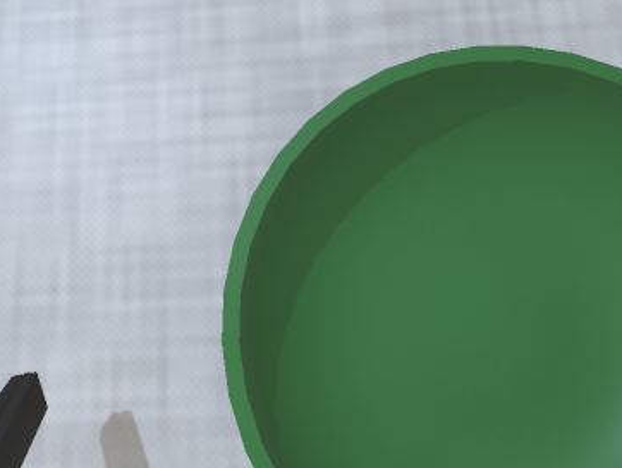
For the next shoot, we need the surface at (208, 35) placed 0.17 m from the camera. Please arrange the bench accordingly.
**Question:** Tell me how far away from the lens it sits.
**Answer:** 0.127 m

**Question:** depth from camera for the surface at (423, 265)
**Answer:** 0.117 m

